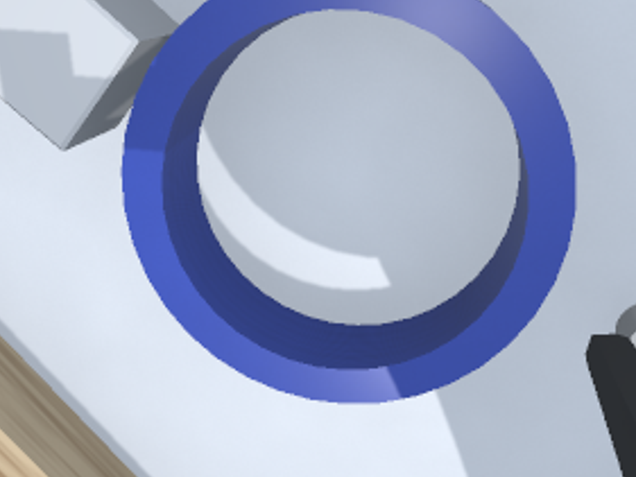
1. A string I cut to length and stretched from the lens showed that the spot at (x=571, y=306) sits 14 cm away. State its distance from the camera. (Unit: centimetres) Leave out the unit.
14
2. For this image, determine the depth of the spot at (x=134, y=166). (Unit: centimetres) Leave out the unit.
12.5
